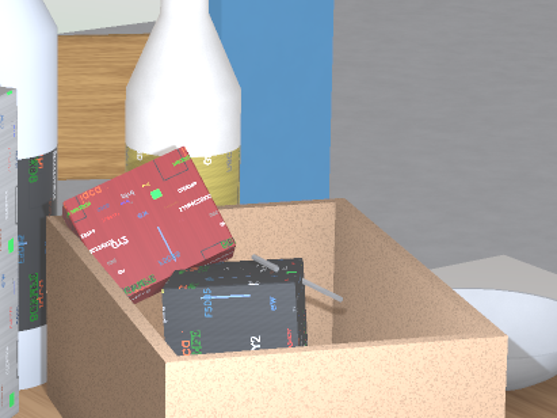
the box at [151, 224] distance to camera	1.87 metres.
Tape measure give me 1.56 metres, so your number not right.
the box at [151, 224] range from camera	1.56 metres.
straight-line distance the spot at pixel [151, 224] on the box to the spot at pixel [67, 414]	0.11 metres.
